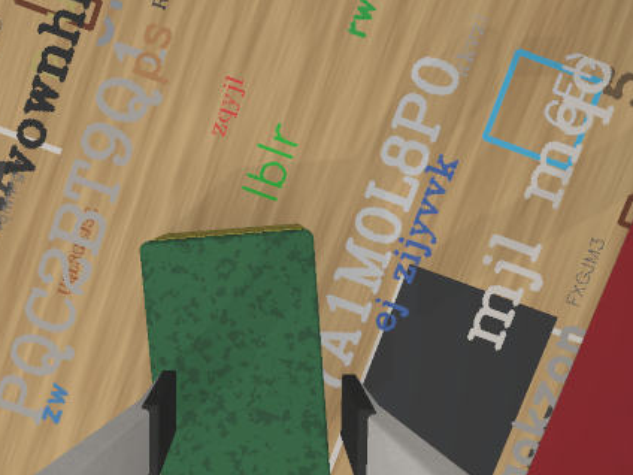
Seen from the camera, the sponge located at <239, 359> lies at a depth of 6.6 inches.
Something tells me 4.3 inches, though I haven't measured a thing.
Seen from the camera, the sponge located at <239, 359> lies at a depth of 6.6 inches.
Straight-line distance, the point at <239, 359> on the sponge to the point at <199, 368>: 0.6 inches.
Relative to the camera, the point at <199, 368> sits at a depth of 6.5 inches.
